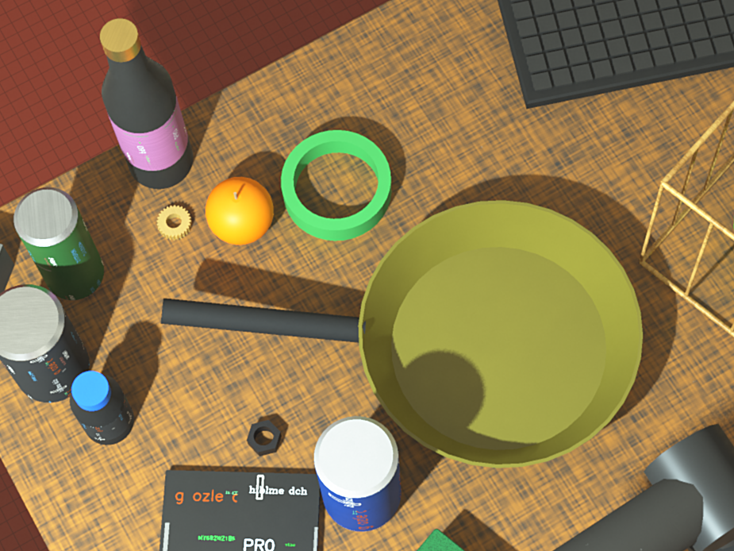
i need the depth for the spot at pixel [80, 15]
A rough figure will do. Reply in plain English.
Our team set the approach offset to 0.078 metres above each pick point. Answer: Seen from the camera, the spot at pixel [80, 15] lies at a depth of 2.7 metres.
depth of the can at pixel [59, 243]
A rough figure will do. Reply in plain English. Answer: Along the camera's viewing axis, the can at pixel [59, 243] is 1.5 metres out.
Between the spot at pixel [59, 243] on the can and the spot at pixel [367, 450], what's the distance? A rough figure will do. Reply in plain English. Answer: The direct distance between the spot at pixel [59, 243] on the can and the spot at pixel [367, 450] works out to 0.3 metres.
